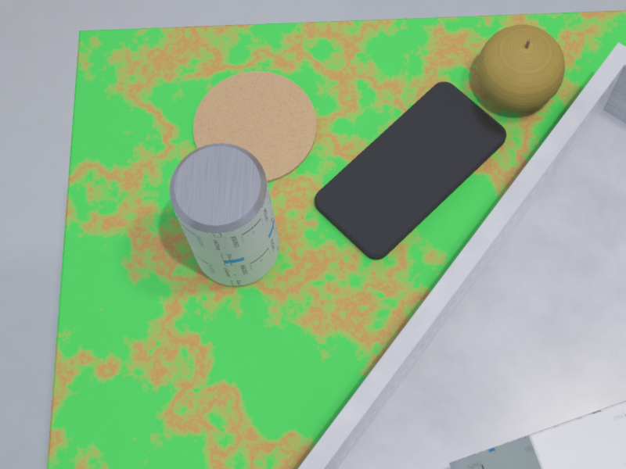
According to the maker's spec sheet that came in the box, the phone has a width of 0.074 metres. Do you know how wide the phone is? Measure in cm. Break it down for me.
Actual size = 7.4 cm (given)
No estimate is needed, so the answer is 7.4 cm.
